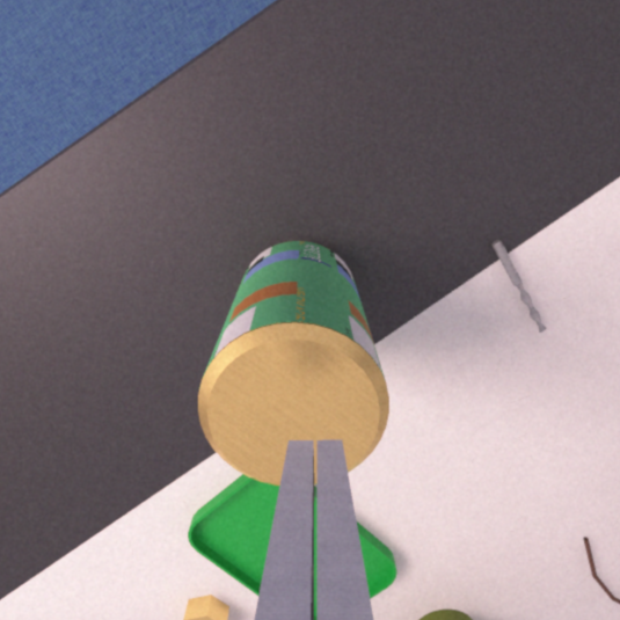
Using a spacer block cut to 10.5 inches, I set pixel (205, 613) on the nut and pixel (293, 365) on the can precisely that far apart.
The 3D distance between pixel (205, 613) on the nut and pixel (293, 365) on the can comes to 10.5 inches.
